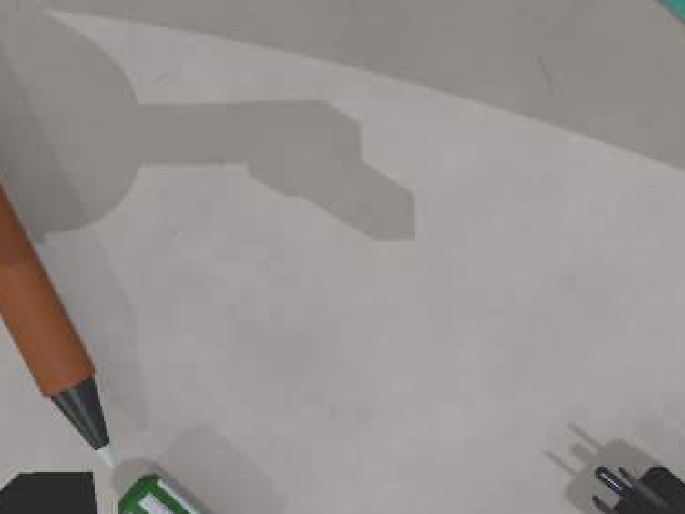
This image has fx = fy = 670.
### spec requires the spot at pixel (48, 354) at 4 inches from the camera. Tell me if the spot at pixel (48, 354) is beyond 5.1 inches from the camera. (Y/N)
Y

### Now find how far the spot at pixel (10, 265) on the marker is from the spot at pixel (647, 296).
approx. 8.3 inches

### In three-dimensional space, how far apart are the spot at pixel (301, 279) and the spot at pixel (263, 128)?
approx. 2.1 inches

